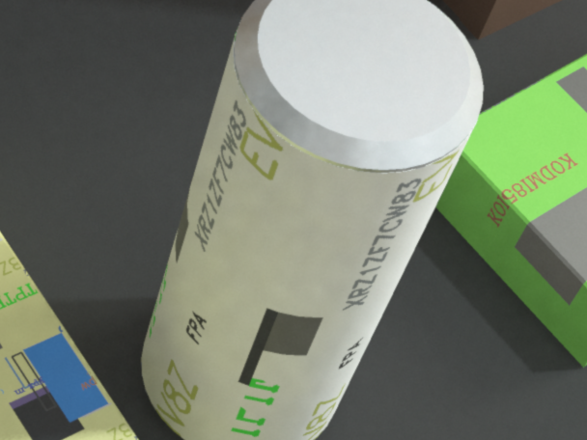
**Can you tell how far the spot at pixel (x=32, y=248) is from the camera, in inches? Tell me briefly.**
19 inches from the camera.

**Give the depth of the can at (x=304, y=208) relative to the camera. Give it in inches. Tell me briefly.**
Looks like 14.5 inches.

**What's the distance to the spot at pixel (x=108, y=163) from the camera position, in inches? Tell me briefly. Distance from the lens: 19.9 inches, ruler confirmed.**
Based on your figure, 19.9 inches.

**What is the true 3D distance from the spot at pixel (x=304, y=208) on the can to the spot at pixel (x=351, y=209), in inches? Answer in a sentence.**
It comes to 0.4 inches.

